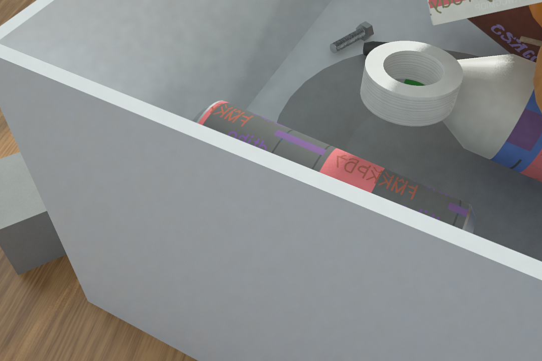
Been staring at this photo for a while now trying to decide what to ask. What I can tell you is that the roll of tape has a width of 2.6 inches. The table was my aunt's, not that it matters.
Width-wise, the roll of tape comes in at 2.6 inches.
